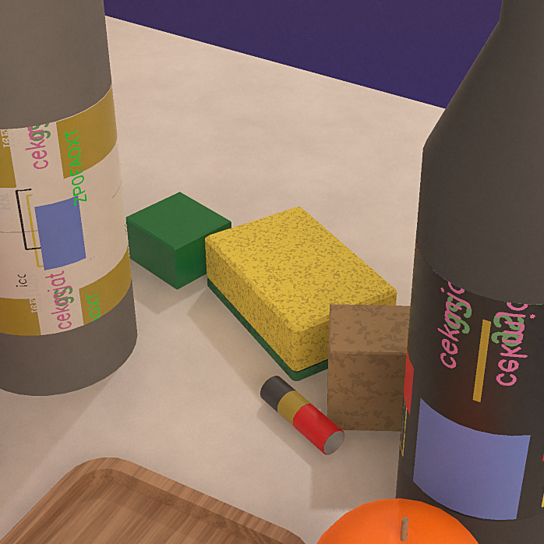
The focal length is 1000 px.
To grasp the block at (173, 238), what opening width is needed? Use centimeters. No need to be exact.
approximately 5 centimetres
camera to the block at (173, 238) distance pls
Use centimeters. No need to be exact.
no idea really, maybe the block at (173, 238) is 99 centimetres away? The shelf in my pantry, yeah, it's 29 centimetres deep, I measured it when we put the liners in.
approximately 59 centimetres
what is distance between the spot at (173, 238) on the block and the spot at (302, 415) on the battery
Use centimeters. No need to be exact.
approximately 15 centimetres
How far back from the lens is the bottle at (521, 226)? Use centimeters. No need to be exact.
approximately 33 centimetres
